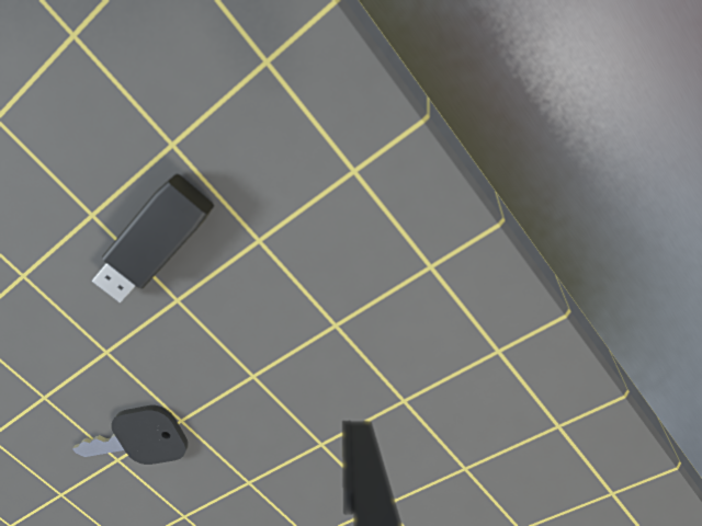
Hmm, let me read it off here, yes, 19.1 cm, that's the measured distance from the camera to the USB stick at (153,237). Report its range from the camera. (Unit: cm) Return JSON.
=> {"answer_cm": 19.1}
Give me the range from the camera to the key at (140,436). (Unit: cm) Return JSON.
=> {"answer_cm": 24.3}
